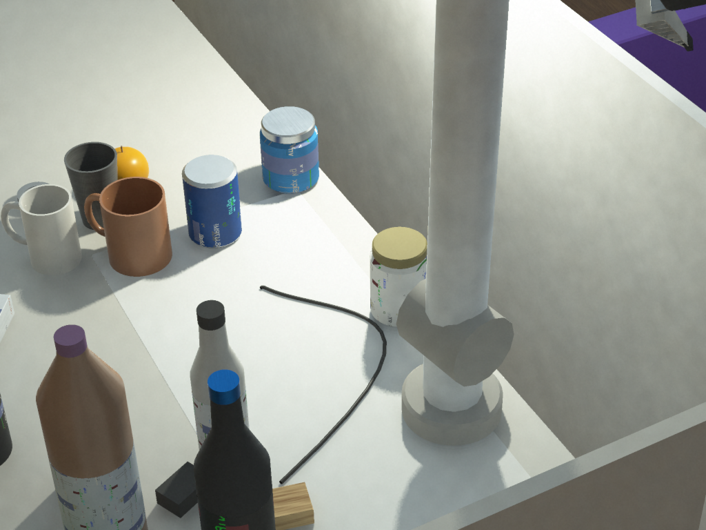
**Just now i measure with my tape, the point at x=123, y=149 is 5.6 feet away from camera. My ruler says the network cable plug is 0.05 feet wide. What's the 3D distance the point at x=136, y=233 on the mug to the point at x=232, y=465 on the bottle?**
It comes to 1.6 feet.

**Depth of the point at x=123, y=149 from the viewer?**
5.6 feet.

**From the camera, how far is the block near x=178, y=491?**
Depth: 4.4 feet.

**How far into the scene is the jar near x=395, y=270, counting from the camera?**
It's 4.9 feet away.

